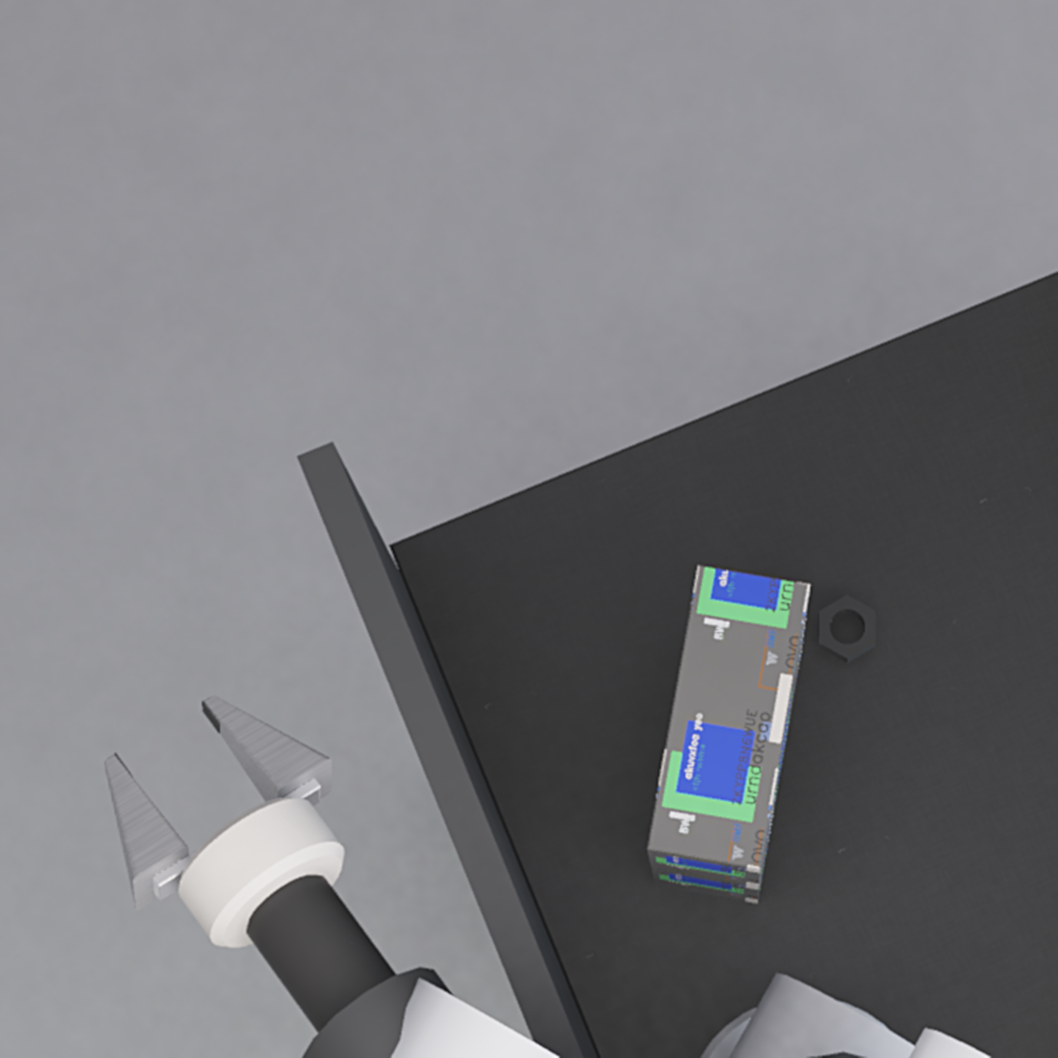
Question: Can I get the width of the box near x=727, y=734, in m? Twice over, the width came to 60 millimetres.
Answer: 0.06 m.

